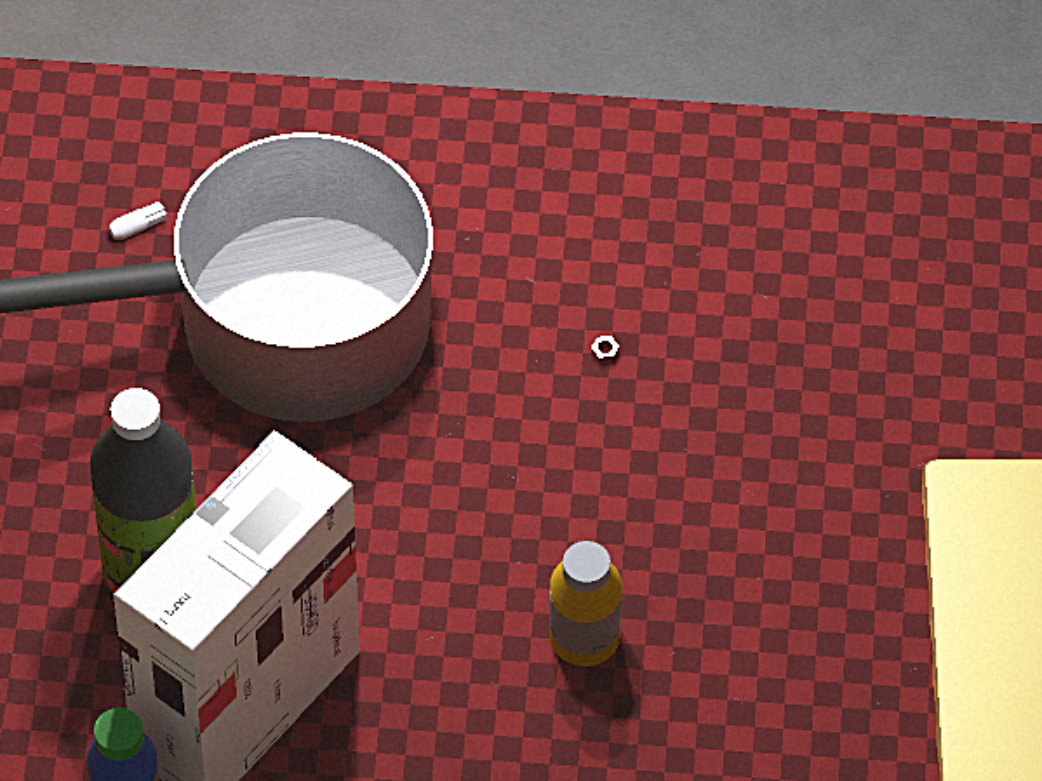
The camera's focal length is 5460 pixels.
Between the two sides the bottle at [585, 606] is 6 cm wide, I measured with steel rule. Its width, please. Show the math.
True size = 6.0 cm (from the question)
Answer: 6.0 cm
